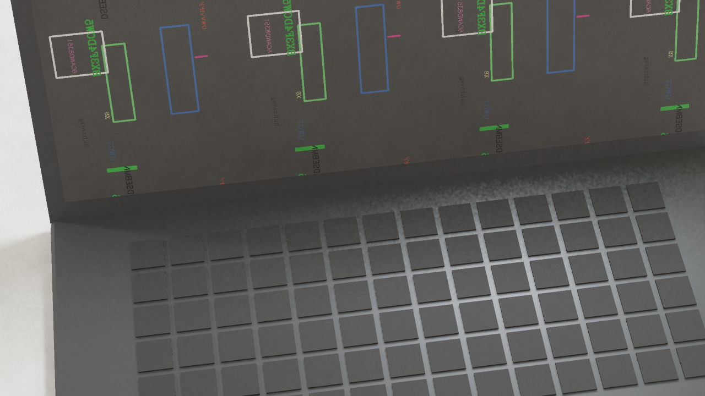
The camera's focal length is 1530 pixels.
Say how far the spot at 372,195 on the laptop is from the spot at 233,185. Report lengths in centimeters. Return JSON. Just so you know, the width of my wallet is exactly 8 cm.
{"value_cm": 7}
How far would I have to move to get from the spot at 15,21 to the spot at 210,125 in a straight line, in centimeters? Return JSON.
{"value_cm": 10}
